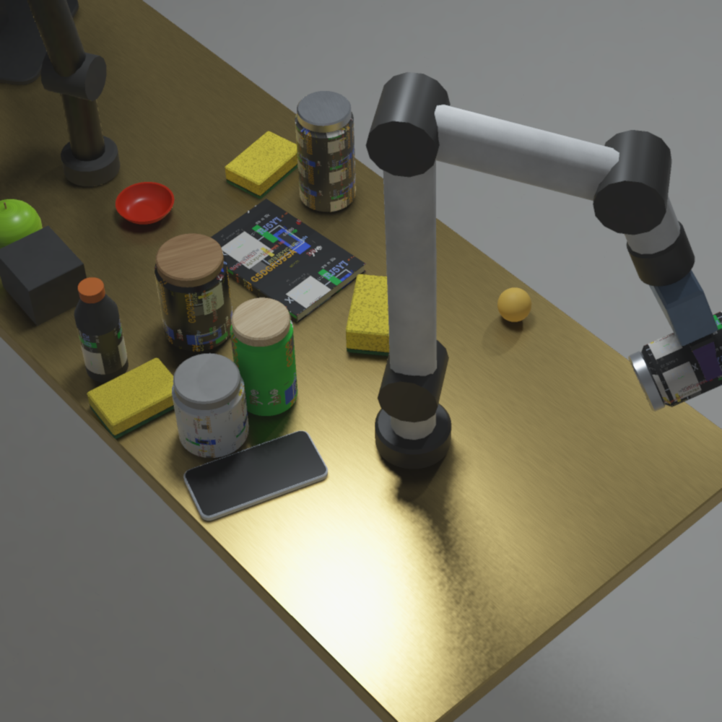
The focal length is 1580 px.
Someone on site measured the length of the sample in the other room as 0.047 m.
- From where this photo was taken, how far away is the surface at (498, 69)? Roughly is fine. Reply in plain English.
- 3.8 m or so.
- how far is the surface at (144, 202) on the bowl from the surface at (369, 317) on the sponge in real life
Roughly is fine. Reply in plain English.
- Around 0.4 m, point to point.
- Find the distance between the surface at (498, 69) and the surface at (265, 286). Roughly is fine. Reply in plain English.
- The distance is about 2 m.
